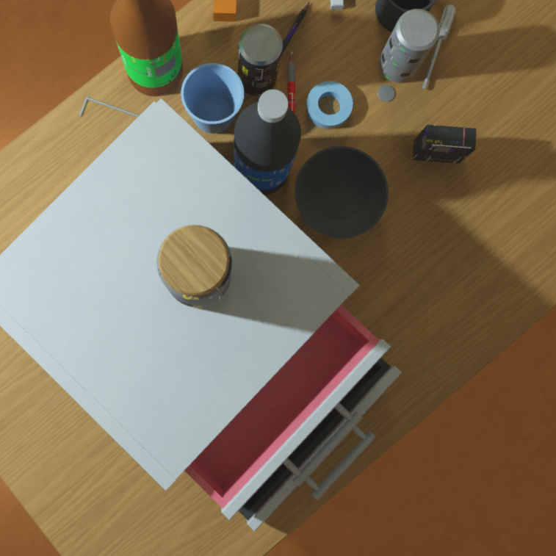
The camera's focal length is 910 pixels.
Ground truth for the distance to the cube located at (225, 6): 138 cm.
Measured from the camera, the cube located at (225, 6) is 138 cm away.
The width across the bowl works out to 14 cm.
